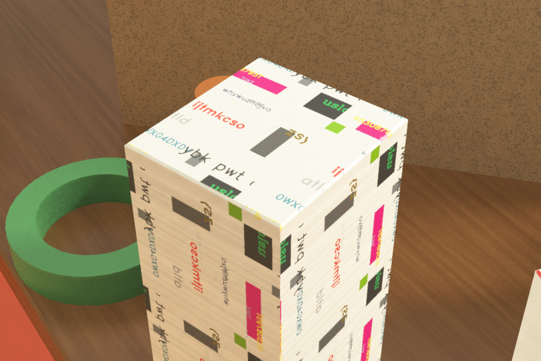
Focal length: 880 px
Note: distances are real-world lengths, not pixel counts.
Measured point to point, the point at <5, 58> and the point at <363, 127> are 50.4cm apart.
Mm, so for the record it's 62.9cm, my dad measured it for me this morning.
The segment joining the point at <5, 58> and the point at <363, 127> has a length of 62.9cm.
